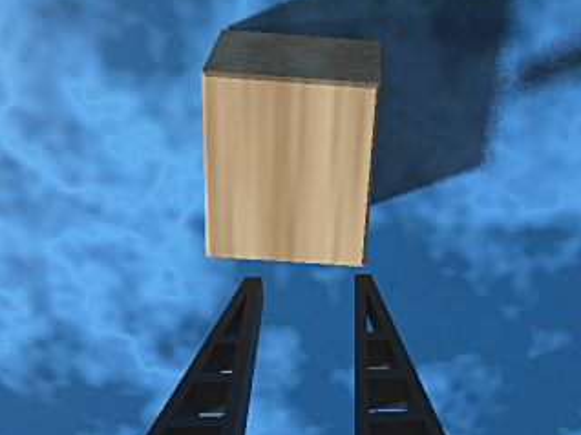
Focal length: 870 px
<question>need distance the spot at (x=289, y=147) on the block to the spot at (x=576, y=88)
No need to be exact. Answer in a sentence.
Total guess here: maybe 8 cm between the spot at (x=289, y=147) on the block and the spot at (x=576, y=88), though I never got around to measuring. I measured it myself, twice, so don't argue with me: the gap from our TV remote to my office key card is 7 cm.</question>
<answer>The spot at (x=289, y=147) on the block and the spot at (x=576, y=88) are 6 cm apart.</answer>
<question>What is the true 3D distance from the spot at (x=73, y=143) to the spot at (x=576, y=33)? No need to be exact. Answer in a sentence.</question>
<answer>The segment joining the spot at (x=73, y=143) and the spot at (x=576, y=33) has a length of 11 cm.</answer>
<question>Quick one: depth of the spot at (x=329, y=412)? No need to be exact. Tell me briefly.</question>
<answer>The spot at (x=329, y=412) sits 23 cm from the camera.</answer>
